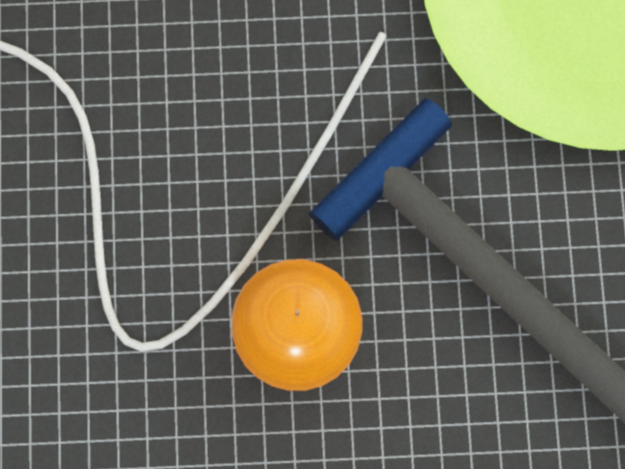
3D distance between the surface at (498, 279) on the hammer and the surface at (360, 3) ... 218 mm
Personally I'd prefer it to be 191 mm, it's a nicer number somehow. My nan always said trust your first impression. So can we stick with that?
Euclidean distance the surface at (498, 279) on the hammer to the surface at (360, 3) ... 218 mm
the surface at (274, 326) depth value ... 895 mm
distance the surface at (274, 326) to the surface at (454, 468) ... 159 mm
